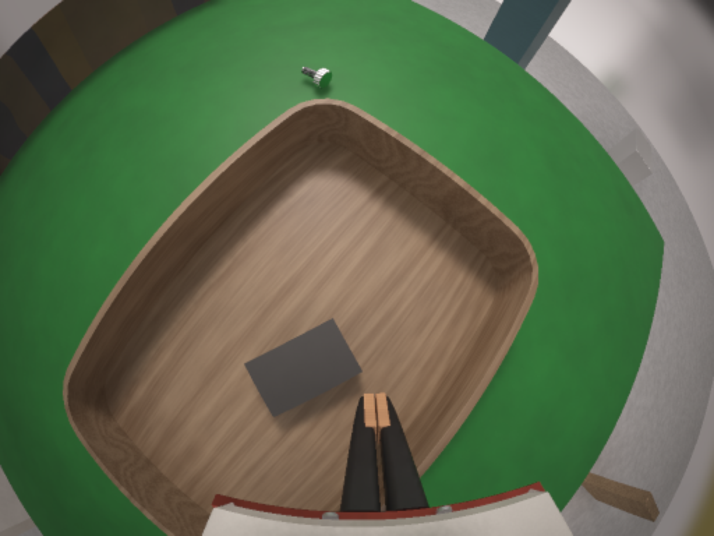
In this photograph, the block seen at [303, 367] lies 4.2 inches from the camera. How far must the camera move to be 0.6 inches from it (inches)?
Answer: 3.6 inches
